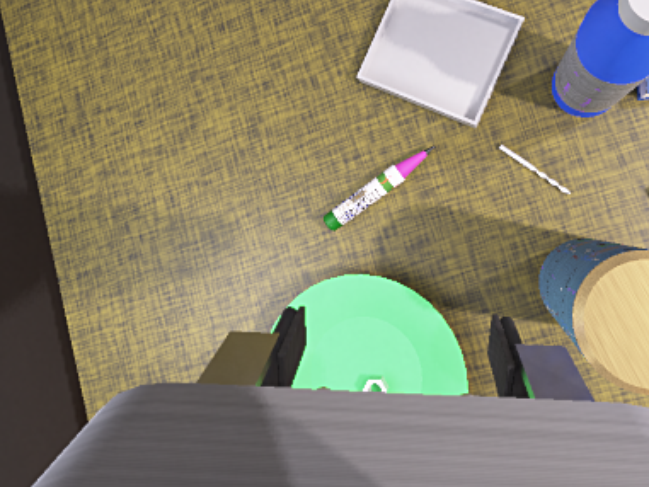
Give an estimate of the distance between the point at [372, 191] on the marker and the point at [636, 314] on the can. 195 mm
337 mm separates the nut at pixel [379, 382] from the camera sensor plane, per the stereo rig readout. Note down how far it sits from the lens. 337 mm
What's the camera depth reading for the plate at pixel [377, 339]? 344 mm
